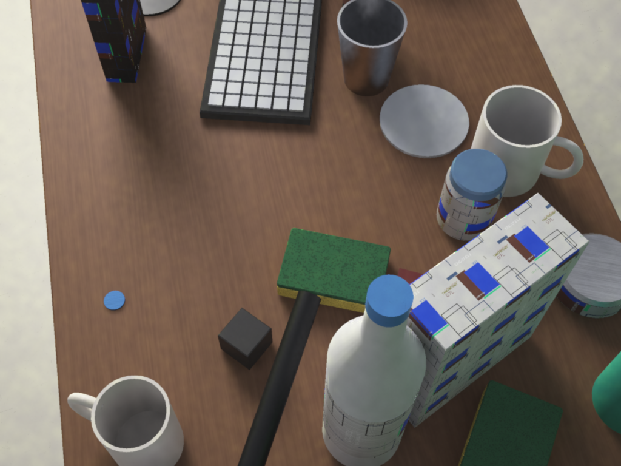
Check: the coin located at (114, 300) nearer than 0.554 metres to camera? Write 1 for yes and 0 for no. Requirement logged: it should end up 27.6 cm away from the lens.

0

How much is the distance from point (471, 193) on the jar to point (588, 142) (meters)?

1.375

